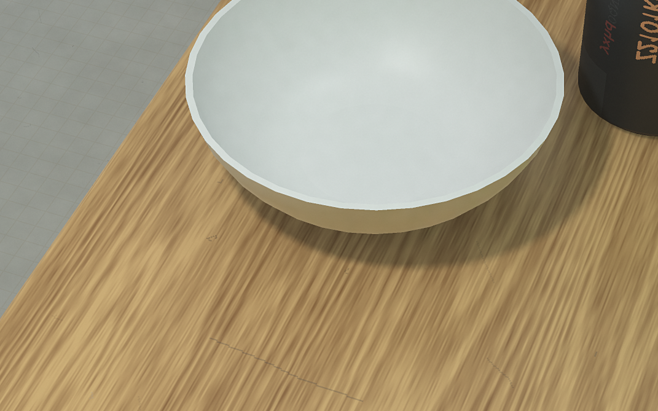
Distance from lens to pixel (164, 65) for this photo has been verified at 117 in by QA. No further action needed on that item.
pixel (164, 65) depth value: 117 in
